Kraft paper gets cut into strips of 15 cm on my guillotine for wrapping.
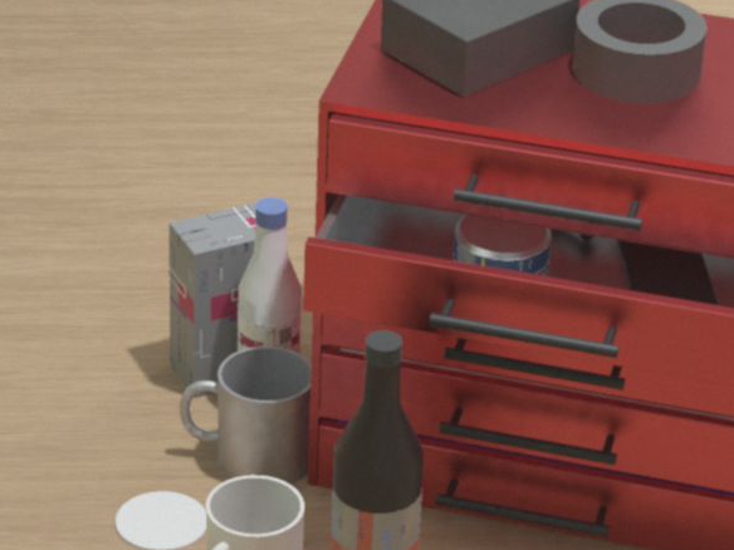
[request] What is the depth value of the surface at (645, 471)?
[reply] About 244 cm.
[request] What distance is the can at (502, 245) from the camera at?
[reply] The can at (502, 245) sits about 238 cm away.
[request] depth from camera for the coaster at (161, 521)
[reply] The coaster at (161, 521) sits about 250 cm away.
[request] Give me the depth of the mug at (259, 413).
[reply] Close to 251 cm.
